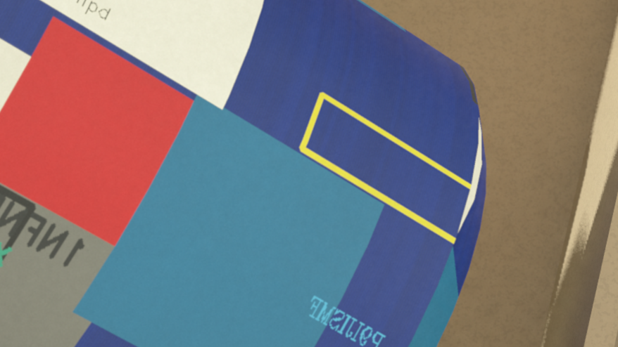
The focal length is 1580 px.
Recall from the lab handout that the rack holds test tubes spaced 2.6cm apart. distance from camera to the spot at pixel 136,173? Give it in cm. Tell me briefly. The spot at pixel 136,173 sits 17.3cm from the camera.
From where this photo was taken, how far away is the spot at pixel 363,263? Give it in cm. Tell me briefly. Seen from the camera, the spot at pixel 363,263 lies at a depth of 18.3cm.
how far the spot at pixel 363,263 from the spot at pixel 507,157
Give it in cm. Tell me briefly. The Euclidean distance from the spot at pixel 363,263 to the spot at pixel 507,157 measures 17.1cm.
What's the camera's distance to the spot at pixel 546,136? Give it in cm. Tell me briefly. The spot at pixel 546,136 sits 35cm from the camera.
